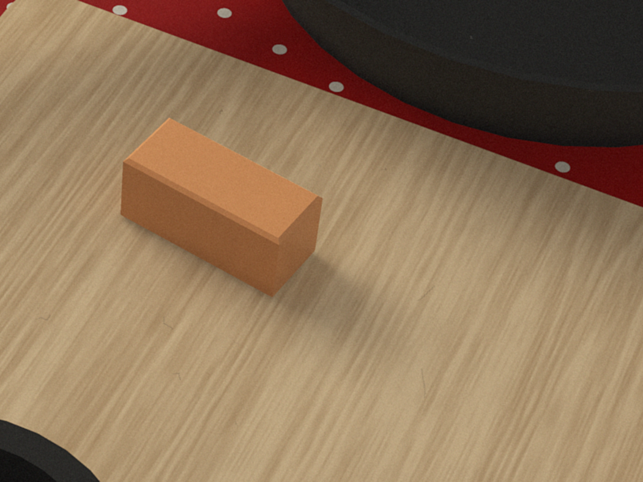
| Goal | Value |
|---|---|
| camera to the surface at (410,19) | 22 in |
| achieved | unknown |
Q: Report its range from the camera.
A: 25.9 in
